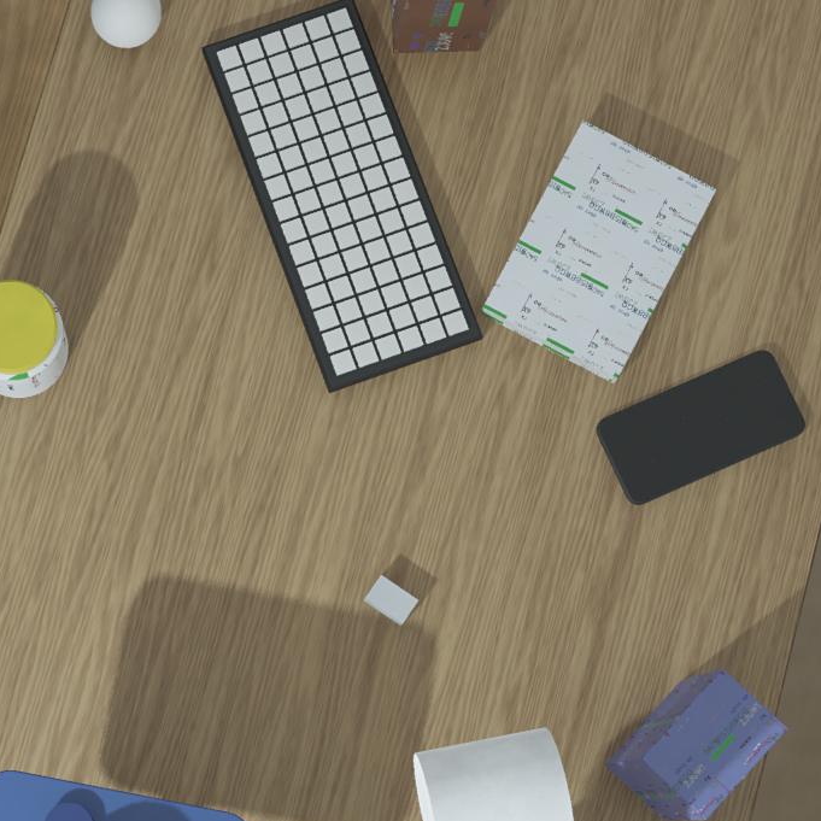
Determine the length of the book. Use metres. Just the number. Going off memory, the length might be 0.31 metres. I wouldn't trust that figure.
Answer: 0.18
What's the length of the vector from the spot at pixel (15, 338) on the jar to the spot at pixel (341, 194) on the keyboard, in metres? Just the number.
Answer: 0.3
